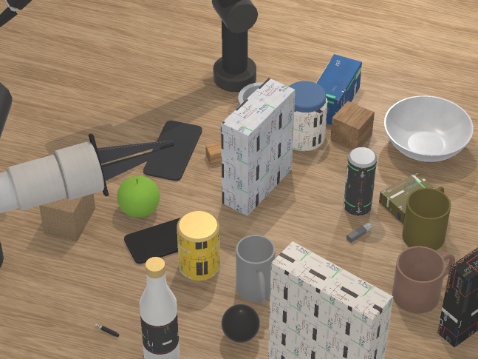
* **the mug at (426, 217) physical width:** 0.08 metres
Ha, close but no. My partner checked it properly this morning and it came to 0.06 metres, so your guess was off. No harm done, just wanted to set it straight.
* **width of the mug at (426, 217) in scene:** 0.06 metres
